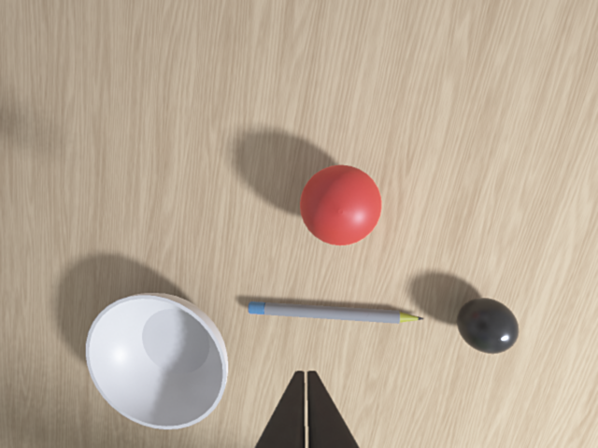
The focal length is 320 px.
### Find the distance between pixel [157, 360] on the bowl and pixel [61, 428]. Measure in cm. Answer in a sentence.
They're about 14.8 cm apart.

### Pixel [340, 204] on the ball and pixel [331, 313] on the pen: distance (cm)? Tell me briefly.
Approximately 10.6 cm.

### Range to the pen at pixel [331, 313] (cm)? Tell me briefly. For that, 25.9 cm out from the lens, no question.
Based on your figure, 25.9 cm.

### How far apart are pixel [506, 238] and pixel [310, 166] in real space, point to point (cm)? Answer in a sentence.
It comes to 16 cm.

